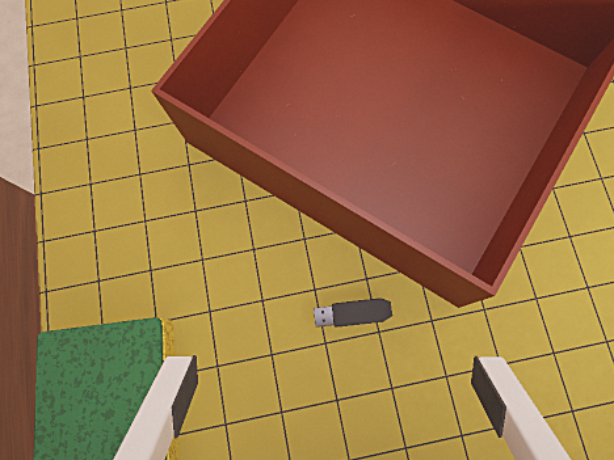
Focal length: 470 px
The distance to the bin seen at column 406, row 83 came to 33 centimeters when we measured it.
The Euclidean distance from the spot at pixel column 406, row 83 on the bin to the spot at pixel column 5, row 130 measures 120.9 centimeters.
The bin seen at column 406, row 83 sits 33 centimeters from the camera.
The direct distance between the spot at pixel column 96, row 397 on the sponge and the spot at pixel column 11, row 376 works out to 45.6 centimeters.
